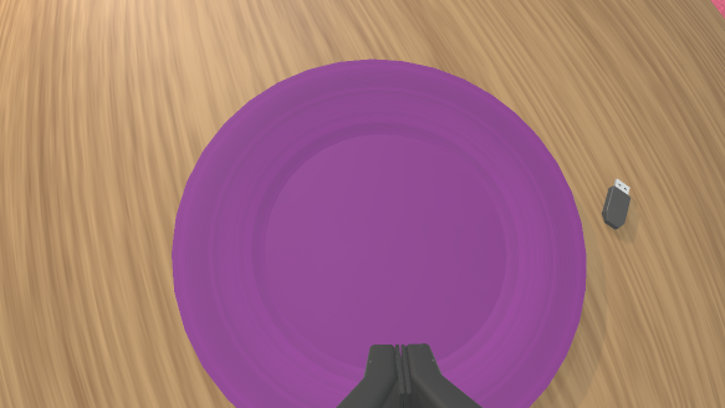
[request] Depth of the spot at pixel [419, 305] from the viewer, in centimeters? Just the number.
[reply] 23.7
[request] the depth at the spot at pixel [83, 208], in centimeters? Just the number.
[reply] 24.1
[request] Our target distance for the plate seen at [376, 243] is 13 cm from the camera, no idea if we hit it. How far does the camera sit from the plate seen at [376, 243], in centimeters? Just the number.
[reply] 24.7
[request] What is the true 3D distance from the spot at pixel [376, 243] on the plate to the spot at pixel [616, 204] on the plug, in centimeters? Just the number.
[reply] 18.5
